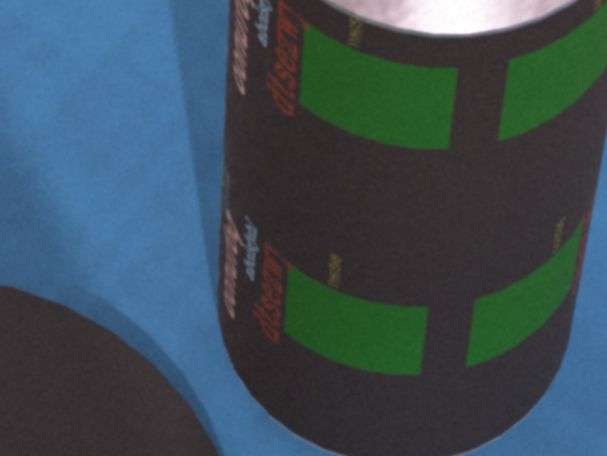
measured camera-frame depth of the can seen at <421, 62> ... 61 cm.
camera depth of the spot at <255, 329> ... 70 cm.
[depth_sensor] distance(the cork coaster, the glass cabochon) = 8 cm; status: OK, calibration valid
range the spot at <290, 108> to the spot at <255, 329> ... 7 cm.
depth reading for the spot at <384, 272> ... 66 cm.
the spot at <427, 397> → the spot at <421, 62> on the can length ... 10 cm.
